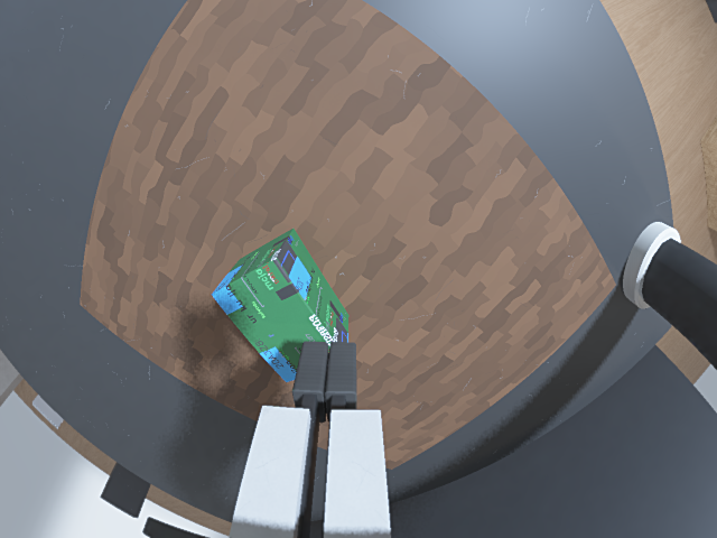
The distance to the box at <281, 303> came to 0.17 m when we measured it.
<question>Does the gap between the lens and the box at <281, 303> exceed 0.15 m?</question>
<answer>yes</answer>
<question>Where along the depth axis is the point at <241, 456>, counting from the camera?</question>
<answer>0.36 m</answer>
